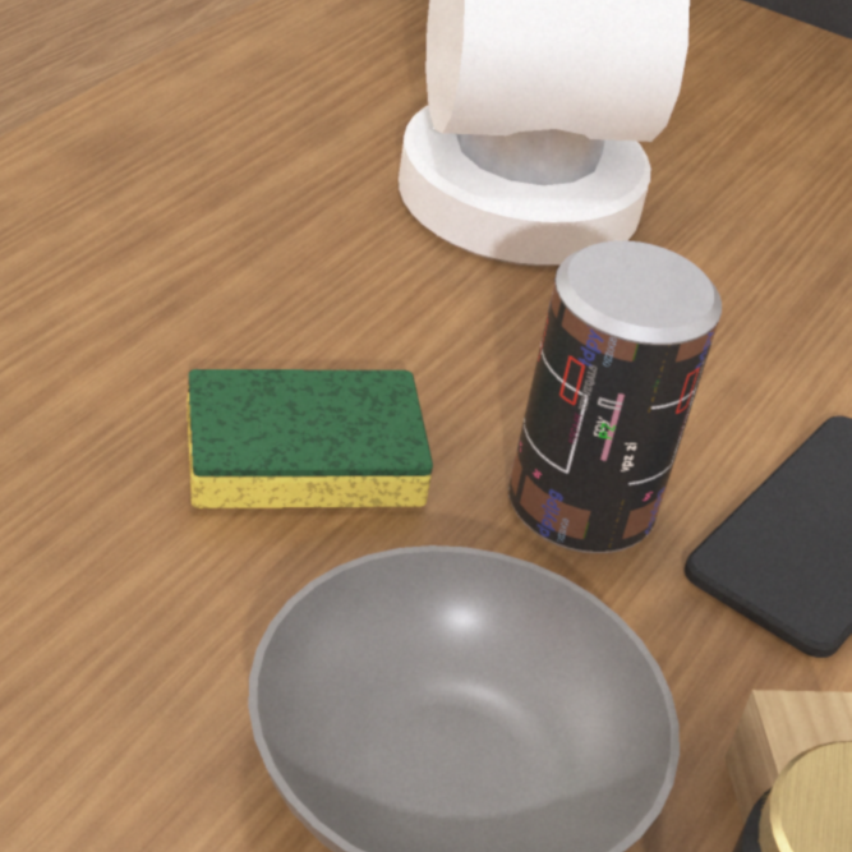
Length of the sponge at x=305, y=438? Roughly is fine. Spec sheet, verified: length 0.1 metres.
0.1 metres
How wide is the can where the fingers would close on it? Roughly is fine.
0.06 metres
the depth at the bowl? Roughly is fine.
0.57 metres
